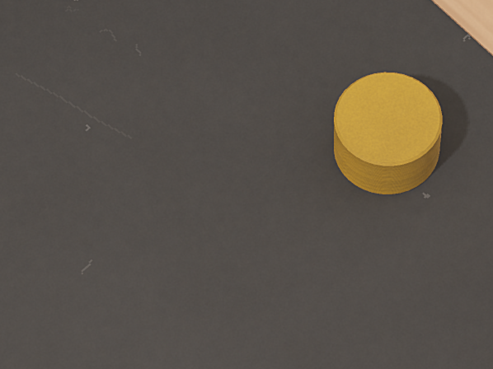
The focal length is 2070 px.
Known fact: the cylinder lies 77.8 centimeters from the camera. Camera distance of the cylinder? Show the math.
Distance = 77.8 cm (given)
Answer: 77.8 cm
